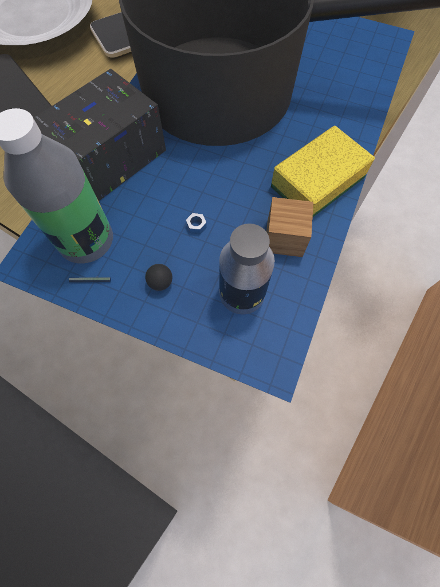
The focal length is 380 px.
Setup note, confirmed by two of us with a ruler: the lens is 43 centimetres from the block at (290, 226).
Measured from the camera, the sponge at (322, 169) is 47 centimetres away.
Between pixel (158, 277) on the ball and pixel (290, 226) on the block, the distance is 16 centimetres.
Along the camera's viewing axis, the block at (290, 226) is 43 centimetres out.
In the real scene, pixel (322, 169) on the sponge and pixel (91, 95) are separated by 30 centimetres, point to point.
